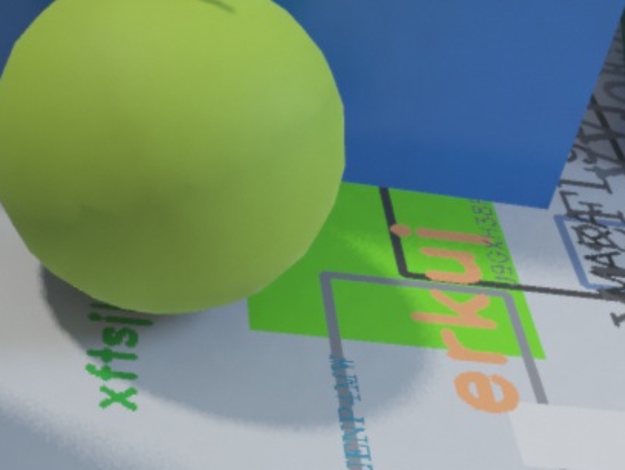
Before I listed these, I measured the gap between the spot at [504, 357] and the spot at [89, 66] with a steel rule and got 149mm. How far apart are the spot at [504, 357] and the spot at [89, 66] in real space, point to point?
149mm
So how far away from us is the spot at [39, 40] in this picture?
344mm
